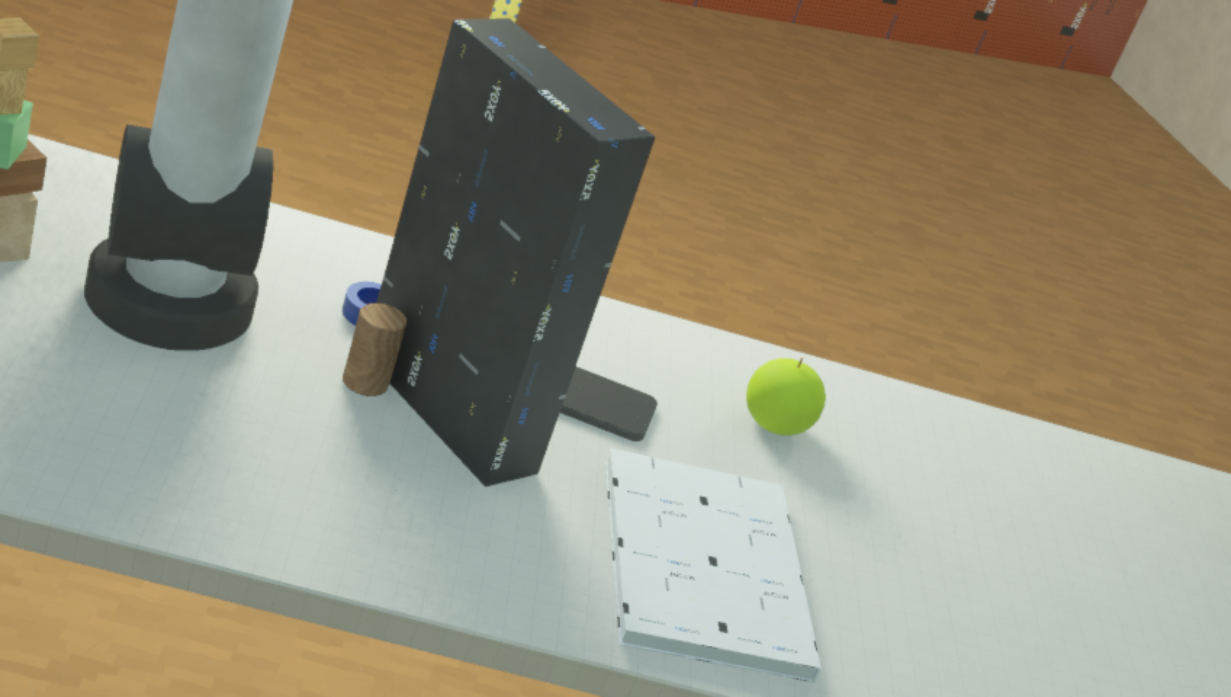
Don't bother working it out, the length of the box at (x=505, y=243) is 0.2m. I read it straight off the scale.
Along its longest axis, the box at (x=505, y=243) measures 0.2m.
